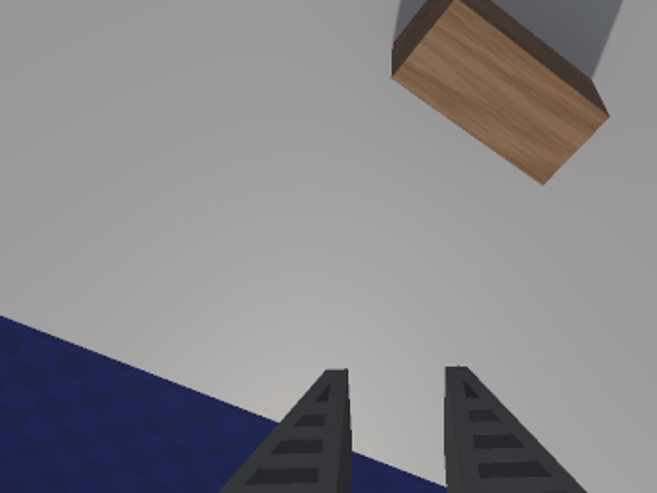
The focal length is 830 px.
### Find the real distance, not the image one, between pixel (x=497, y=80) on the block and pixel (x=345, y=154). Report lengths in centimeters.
Approximately 5.8 cm

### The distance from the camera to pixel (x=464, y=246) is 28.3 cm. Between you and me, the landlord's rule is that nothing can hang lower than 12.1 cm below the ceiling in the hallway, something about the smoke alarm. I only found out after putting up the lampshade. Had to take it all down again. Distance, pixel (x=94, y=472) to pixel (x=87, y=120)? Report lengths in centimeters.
Approximately 162 cm

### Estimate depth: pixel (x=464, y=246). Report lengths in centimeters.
28.3 cm

